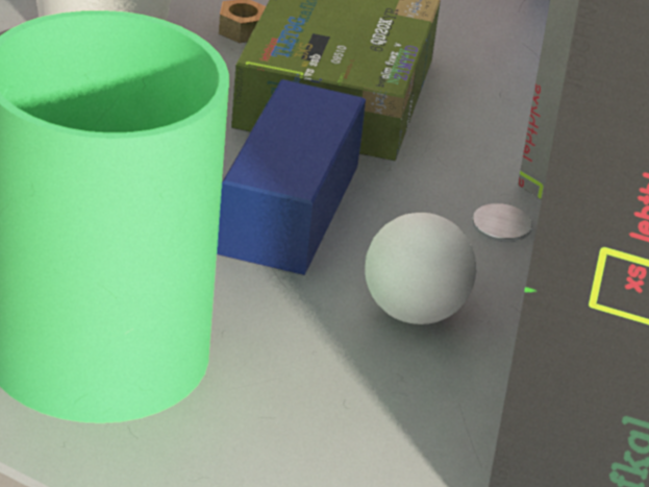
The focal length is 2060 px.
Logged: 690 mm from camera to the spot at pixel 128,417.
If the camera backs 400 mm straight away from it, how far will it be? 1090 mm
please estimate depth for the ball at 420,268 721 mm
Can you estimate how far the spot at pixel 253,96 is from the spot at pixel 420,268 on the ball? 142 mm
